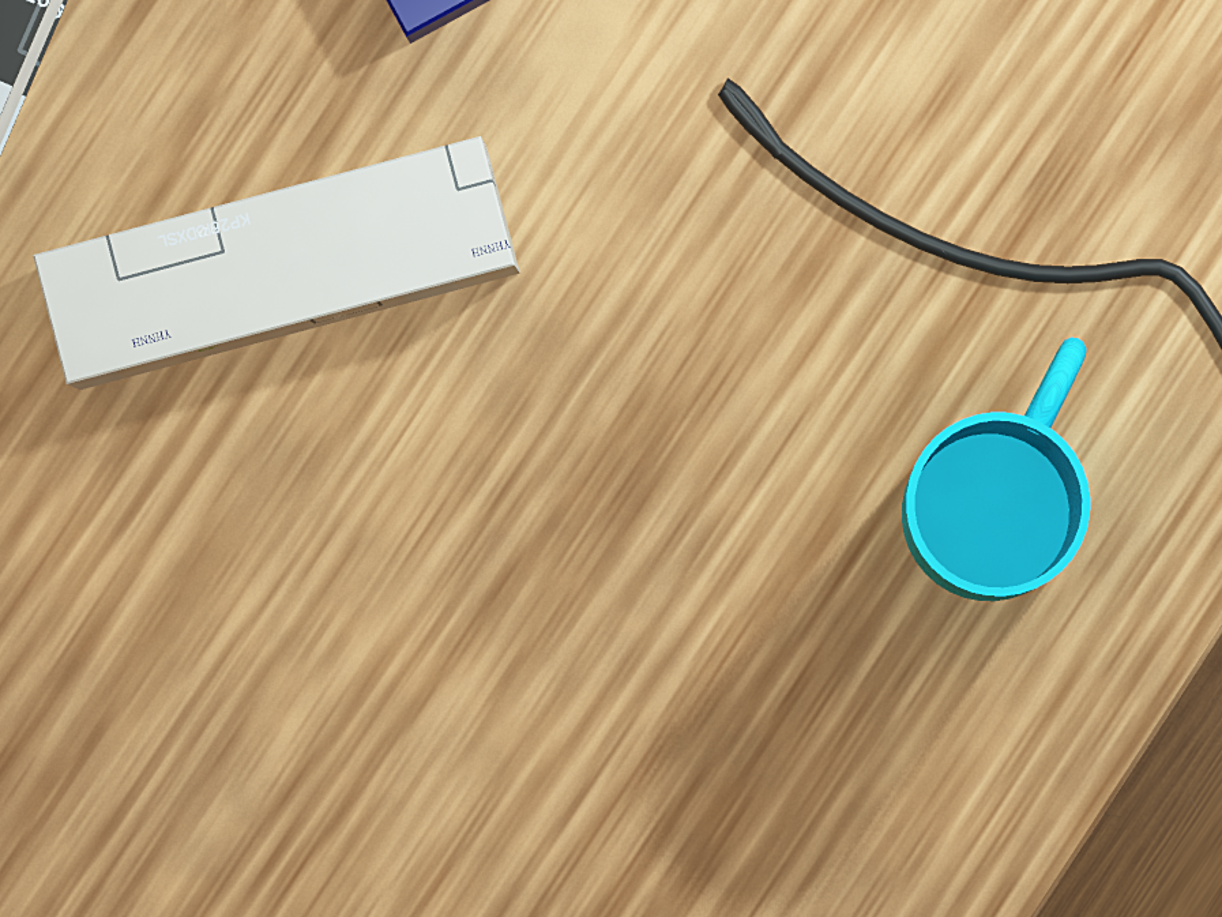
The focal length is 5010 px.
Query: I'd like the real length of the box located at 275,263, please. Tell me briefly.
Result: around 0.17 m
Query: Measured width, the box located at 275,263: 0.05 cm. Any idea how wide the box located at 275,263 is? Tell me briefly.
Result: I think there's been a mix-up: it looks like 0.05 m, not 0.05 cm.
